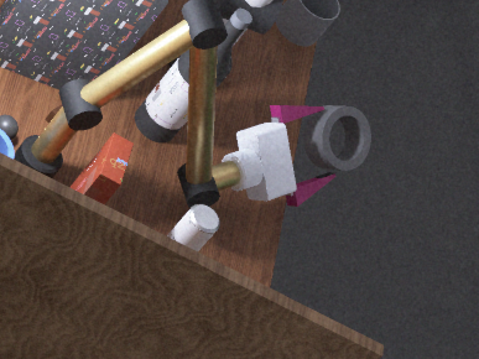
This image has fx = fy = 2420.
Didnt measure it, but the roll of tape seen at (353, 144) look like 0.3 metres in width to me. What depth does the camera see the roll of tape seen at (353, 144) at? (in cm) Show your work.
True span ≈ 11.7 cm
Endpoints: (303, 138), (370, 138)
Span in the image = 370 − 303 = 67 px
Distance = focal length × true span ÷ span in the image = 2420 × 11.7 ÷ 67 = 422.6 cm
